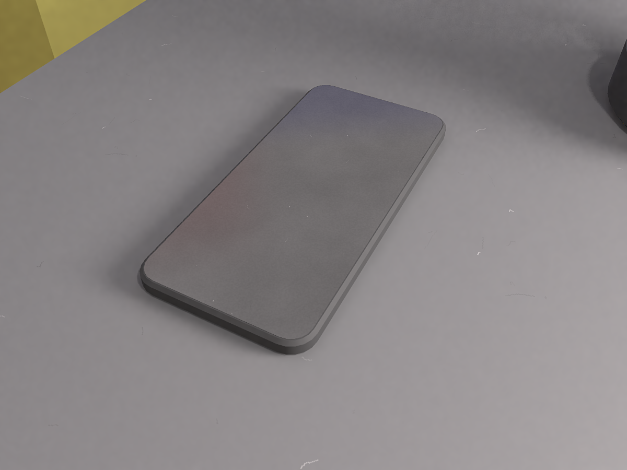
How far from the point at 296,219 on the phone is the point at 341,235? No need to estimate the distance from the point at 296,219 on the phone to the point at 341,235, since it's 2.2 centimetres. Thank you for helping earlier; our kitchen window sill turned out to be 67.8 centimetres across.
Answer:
2.2 centimetres
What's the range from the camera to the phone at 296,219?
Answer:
26.7 centimetres
